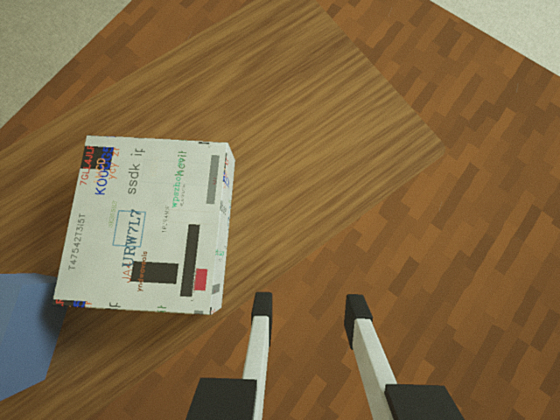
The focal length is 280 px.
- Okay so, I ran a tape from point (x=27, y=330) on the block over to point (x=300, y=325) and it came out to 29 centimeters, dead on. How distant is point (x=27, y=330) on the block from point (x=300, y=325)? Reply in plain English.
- The 3D distance between point (x=27, y=330) on the block and point (x=300, y=325) comes to 29 centimeters.
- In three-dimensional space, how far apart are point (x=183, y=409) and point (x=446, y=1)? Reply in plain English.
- The Euclidean distance from point (x=183, y=409) to point (x=446, y=1) measures 193.5 centimeters.
